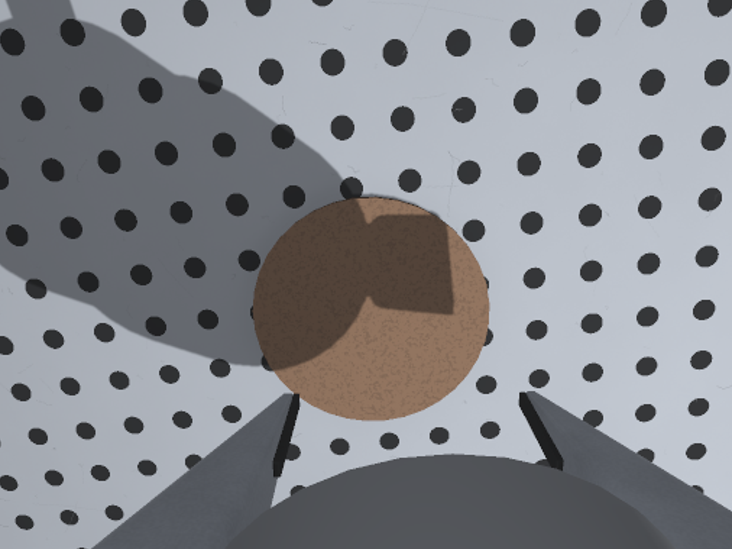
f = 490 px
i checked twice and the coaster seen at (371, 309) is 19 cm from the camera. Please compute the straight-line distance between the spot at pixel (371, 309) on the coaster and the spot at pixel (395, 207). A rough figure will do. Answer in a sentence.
The spot at pixel (371, 309) on the coaster and the spot at pixel (395, 207) are 4 cm apart.
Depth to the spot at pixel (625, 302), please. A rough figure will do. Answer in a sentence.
The z-distance from the camera to the spot at pixel (625, 302) is 19 cm.
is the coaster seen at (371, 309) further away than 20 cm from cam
No
